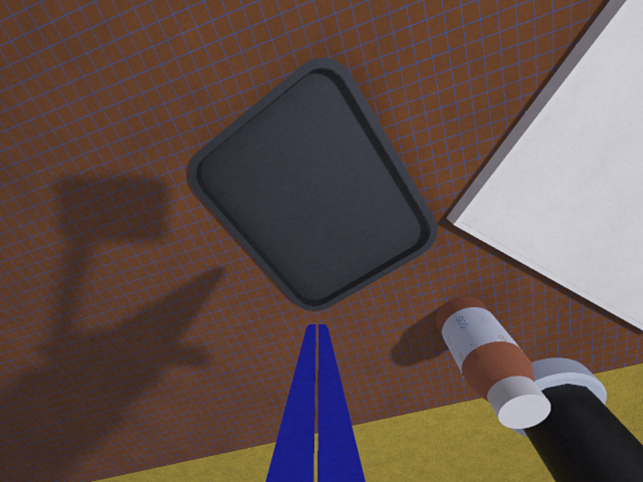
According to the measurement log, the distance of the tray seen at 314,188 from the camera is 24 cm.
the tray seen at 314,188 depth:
24 cm
